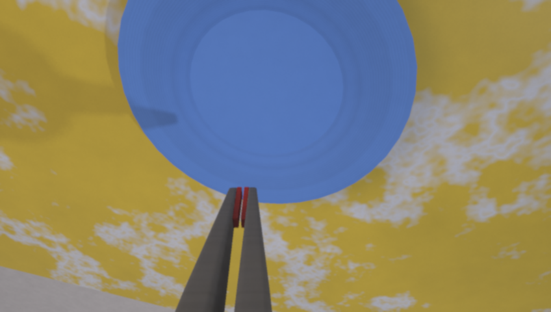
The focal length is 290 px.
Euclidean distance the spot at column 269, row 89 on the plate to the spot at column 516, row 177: 17.4 cm
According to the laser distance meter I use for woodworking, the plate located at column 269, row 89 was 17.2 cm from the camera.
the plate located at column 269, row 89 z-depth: 17.2 cm
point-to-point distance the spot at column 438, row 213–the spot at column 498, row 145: 6.7 cm
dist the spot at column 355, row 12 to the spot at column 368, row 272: 23.9 cm
